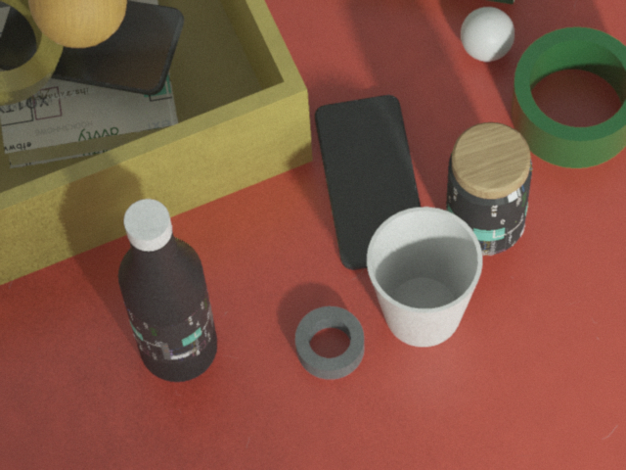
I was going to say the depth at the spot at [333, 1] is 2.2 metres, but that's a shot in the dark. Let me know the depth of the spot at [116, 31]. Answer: about 1.7 metres
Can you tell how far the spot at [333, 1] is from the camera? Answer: about 1.8 metres
